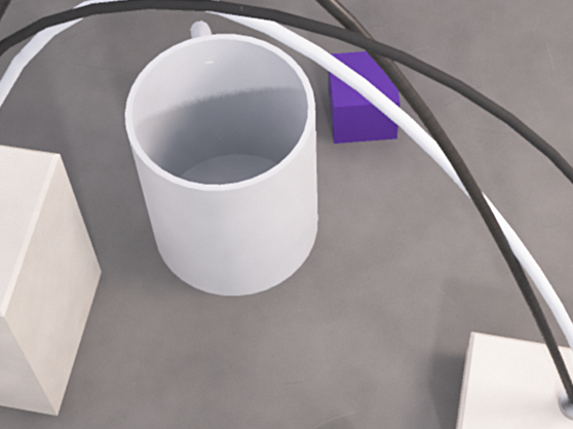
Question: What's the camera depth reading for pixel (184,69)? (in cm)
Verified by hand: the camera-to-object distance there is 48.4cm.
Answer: 48.4cm

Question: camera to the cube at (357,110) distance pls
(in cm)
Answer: Around 52.8cm

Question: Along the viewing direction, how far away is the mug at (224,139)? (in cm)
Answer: Around 53.3cm

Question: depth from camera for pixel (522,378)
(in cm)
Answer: Around 46.6cm

